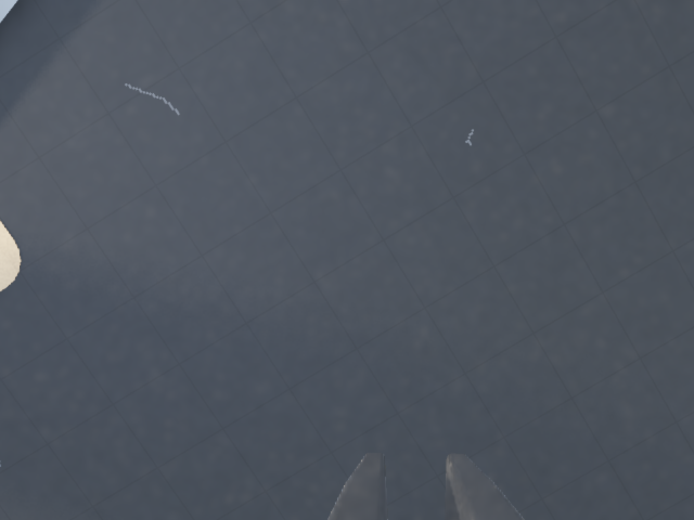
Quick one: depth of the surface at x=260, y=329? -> 183mm
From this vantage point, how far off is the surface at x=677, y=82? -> 171mm
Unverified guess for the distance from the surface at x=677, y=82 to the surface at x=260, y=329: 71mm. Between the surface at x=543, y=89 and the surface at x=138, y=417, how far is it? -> 146mm
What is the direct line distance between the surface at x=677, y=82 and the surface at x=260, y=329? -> 133mm
